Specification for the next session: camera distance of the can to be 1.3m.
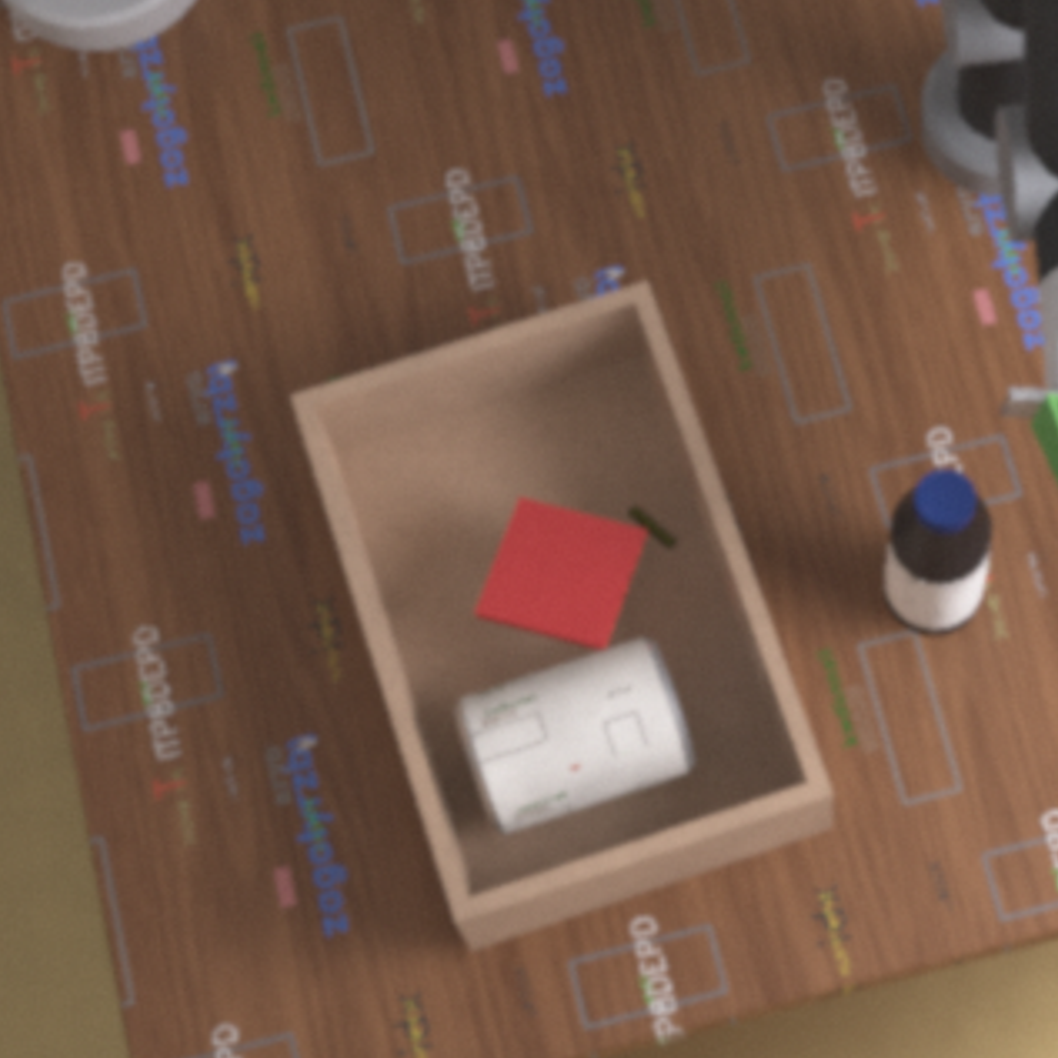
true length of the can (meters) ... 0.11
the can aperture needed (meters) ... 0.07
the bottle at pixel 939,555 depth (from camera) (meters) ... 1.45
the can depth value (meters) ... 1.47
